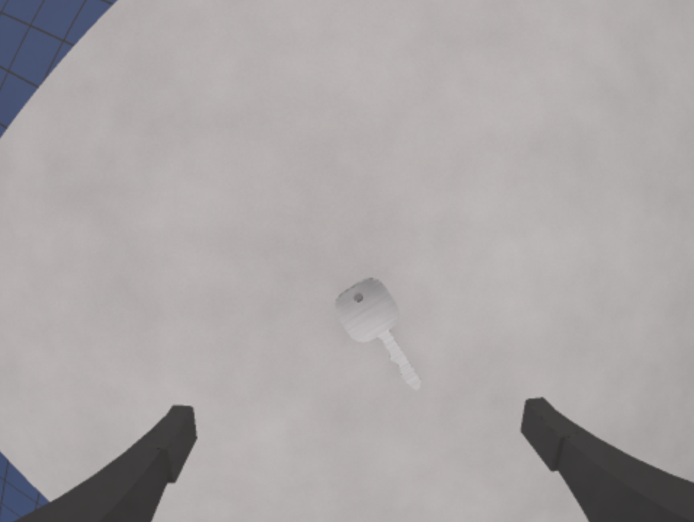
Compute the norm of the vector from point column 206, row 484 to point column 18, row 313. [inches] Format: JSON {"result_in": 5}
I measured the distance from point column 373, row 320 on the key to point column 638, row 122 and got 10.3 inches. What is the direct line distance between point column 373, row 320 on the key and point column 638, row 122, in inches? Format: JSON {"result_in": 10.3}
